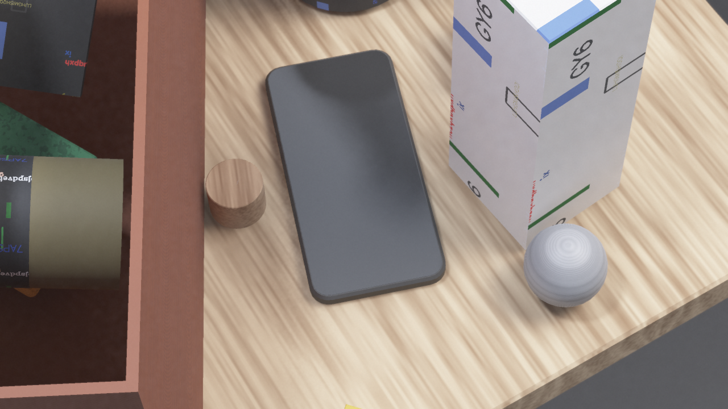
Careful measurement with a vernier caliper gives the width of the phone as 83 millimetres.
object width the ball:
48 millimetres
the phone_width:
83 millimetres
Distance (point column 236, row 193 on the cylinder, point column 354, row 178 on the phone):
75 millimetres
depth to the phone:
1070 millimetres
